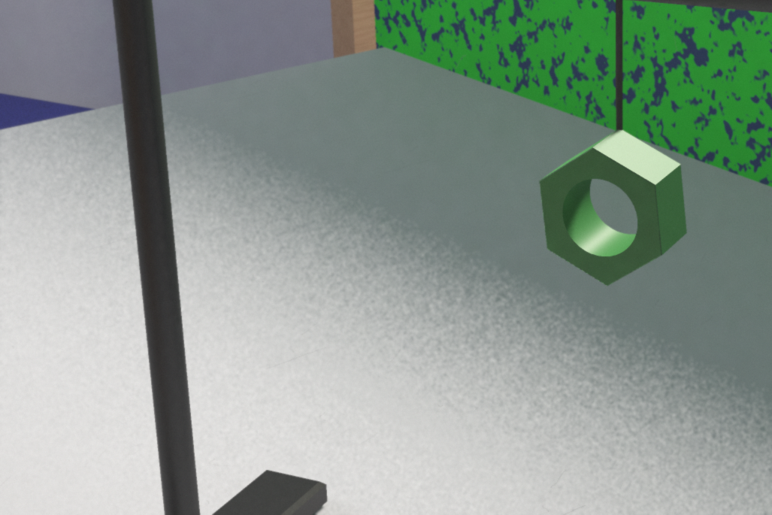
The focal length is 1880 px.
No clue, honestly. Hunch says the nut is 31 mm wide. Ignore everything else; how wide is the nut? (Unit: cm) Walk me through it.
Depth ≈ 57.4 cm
Edges: (548, 249), (680, 166)
Size in pixels = √((680 - 548)² + (249 - 166)²) = 156 px
Real size = depth × size in pixels / focal length = 57.4 × 156 / 1880 = 4.8 cm
